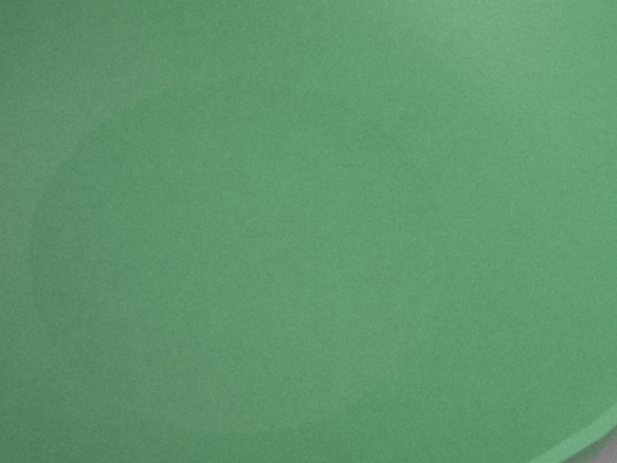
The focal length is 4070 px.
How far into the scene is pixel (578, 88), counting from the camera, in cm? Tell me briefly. Roughly 76.9 cm from the viewpoint.
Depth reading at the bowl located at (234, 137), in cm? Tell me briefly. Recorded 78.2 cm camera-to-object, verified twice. The camera is 78.2 cm from the bowl located at (234, 137).
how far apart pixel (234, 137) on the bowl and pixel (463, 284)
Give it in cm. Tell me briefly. 5.5 cm
